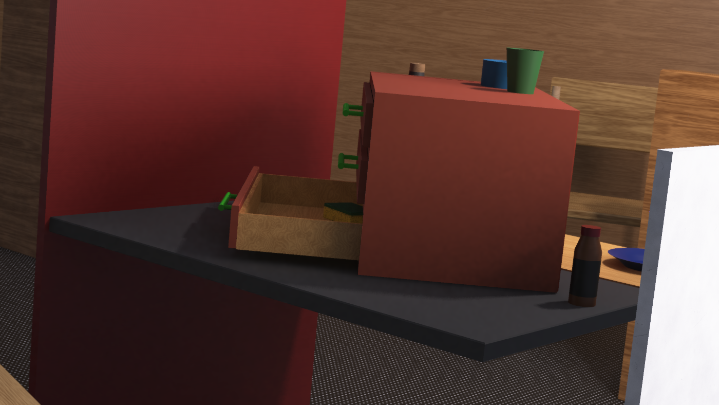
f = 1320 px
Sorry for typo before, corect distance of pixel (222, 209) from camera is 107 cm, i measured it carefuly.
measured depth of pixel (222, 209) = 107 cm
